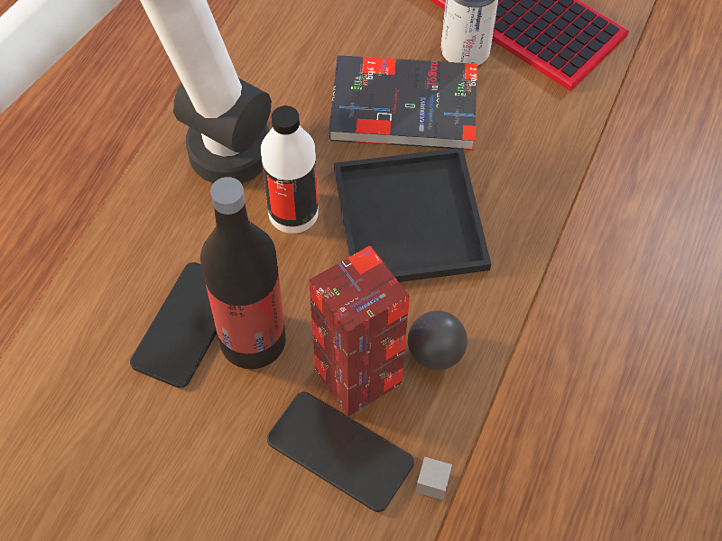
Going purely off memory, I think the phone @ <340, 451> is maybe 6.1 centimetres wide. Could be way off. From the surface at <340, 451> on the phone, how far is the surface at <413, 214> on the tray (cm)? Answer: 32.1
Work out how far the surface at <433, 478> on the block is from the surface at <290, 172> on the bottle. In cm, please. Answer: 37
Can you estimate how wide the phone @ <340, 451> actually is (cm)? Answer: 7.2
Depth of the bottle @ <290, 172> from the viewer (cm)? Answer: 123.3
